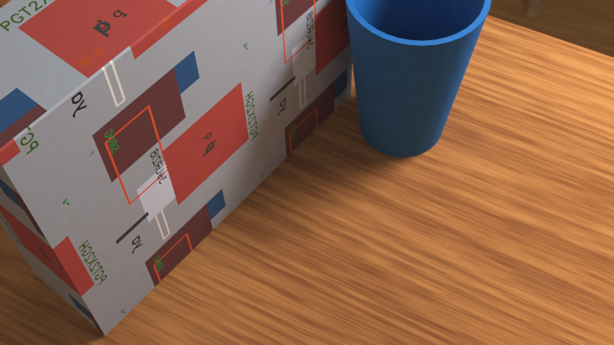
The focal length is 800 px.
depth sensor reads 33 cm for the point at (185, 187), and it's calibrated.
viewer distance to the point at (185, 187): 33 cm
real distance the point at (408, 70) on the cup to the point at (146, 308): 15.4 cm
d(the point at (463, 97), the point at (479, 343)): 13.5 cm
